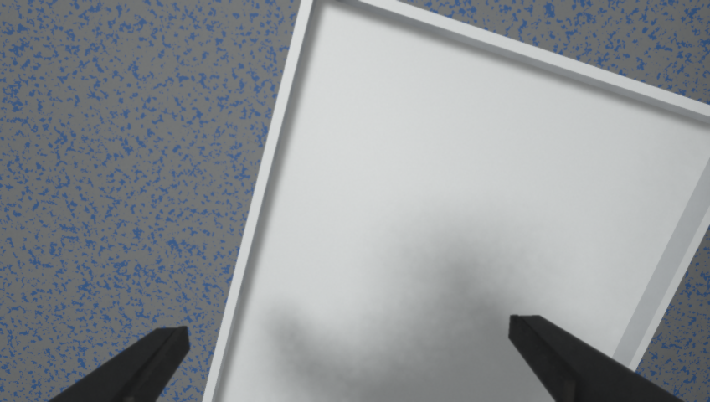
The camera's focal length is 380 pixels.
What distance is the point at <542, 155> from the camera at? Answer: 158mm.
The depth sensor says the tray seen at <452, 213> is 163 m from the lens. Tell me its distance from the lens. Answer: That 163 m doesn't fit this picture. I'd estimate 163mm.
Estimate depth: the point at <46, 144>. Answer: 156mm.
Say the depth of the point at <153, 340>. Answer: 95mm.
